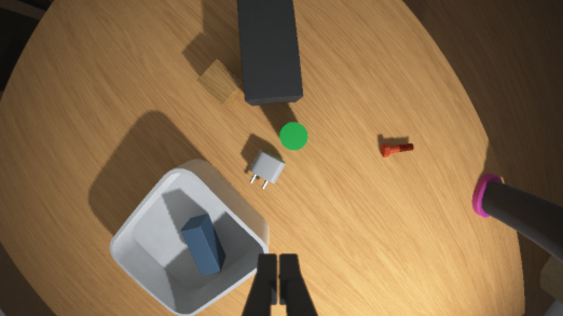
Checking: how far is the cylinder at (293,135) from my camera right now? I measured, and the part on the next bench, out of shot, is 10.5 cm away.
30.5 cm
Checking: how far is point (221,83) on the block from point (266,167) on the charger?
12.8 cm
